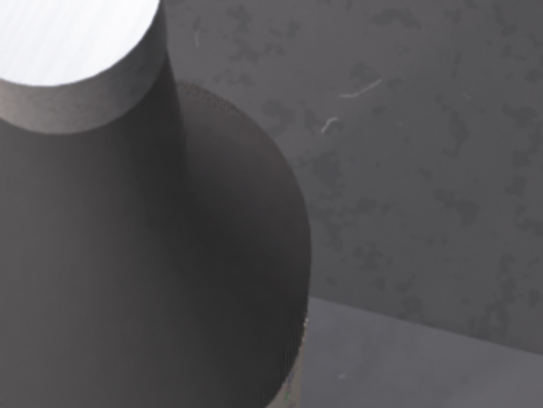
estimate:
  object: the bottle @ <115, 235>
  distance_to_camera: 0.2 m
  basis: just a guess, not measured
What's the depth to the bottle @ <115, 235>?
0.272 m
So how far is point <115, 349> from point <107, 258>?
0.025 m
